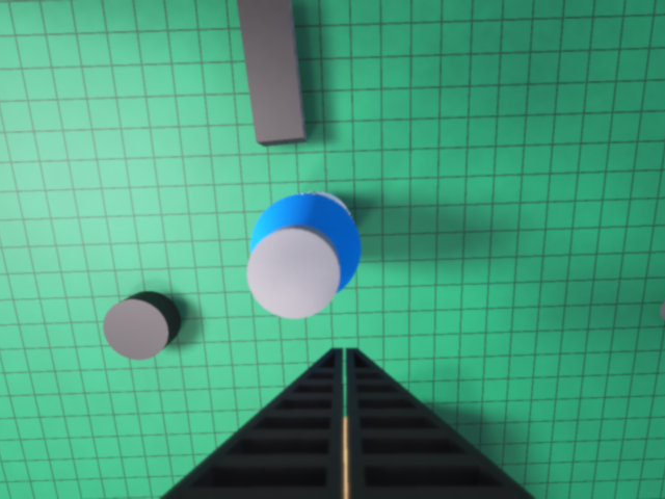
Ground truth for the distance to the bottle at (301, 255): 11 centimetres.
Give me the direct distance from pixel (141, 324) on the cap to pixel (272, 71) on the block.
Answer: 21 centimetres
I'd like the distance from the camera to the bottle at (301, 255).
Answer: 11 centimetres
